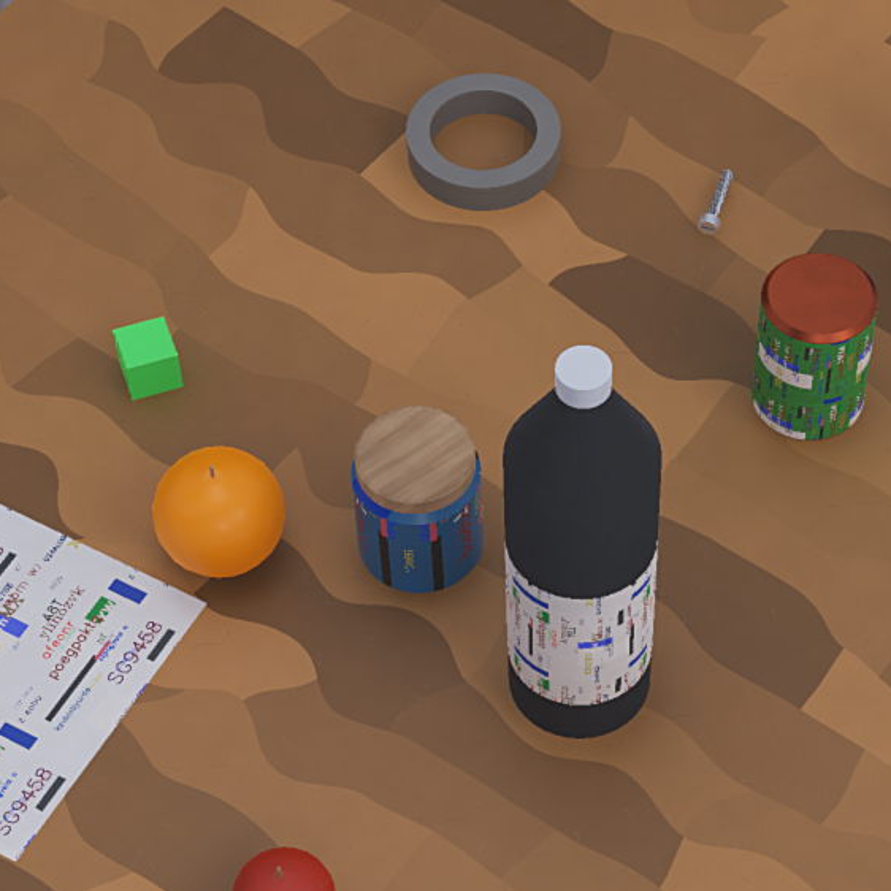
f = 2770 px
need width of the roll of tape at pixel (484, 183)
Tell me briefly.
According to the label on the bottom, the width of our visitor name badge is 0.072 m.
I'd estimate 0.11 m.
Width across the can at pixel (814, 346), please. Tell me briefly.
It's about 0.07 m across.
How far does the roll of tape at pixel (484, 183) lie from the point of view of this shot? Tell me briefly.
The roll of tape at pixel (484, 183) sits about 1.92 m away.
